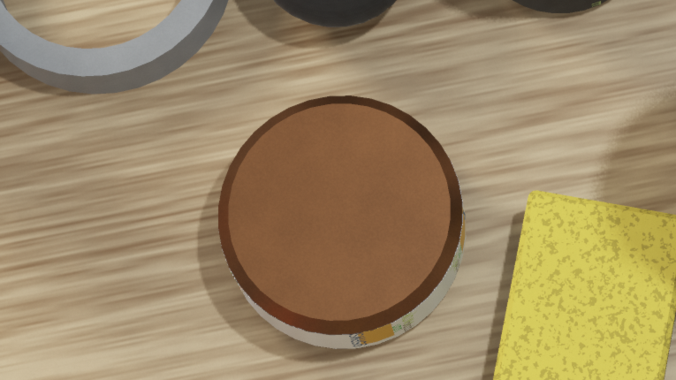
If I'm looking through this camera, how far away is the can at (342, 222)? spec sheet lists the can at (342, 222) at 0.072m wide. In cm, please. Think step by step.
Real size: about 7.2 cm (as stated)
Edges: (222, 246), (461, 198)
Size in pixels = sqrt((461 - 222)^2 + (246 - 198)^2) = 244 px
Focal length: about 3260 px
Distance from the camera = focal length * real size / size in pixels = 3260 * 7.2 / 244 = 96.2 cm
